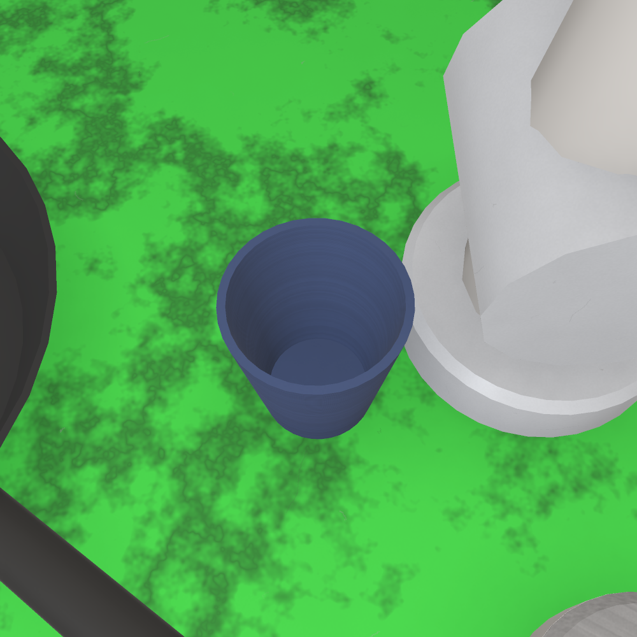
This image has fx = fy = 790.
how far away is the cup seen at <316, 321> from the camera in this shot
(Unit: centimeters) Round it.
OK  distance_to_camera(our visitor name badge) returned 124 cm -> 32 cm
